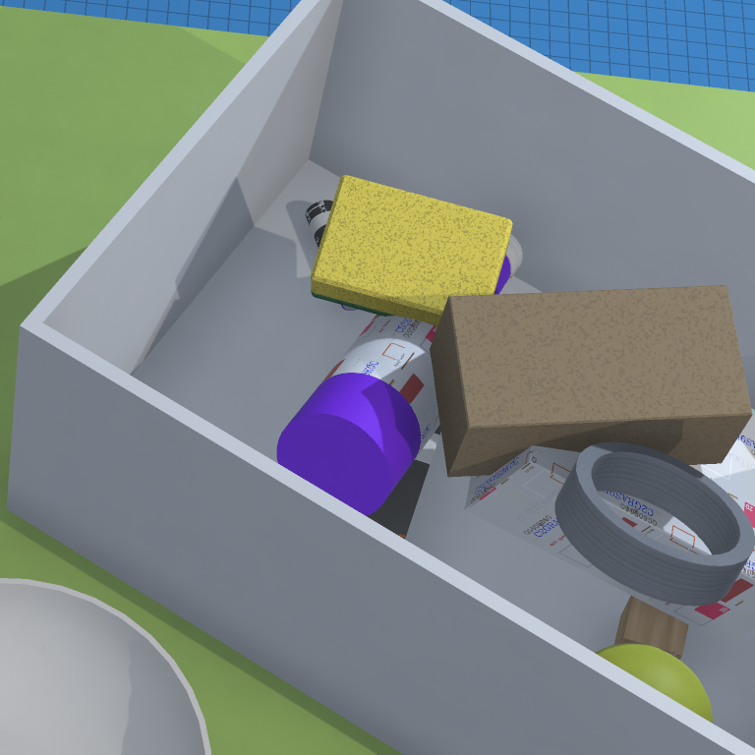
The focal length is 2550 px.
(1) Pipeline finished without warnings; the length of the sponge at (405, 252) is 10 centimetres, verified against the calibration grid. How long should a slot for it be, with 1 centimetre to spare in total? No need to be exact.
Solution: 11 centimetres.
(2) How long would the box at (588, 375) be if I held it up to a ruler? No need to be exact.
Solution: 17 centimetres.
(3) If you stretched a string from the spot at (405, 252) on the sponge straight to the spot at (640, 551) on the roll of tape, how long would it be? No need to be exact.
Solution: 24 centimetres.
